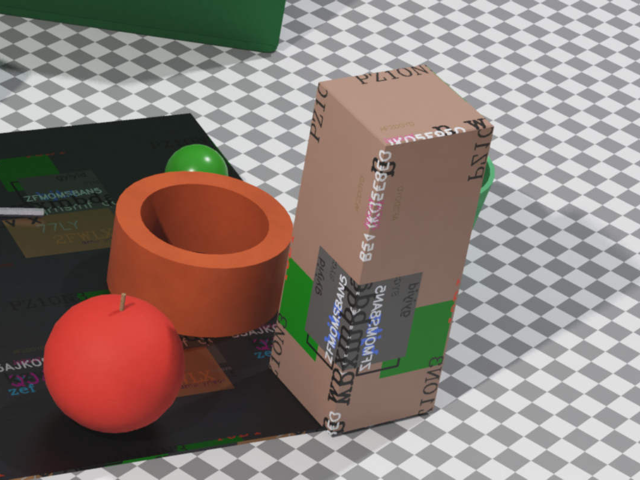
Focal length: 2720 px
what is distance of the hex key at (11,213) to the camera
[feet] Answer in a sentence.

The depth is 5.4 feet.

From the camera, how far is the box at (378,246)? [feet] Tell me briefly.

Around 4.7 feet.

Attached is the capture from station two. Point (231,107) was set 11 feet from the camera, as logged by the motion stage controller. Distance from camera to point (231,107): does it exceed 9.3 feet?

Yep.

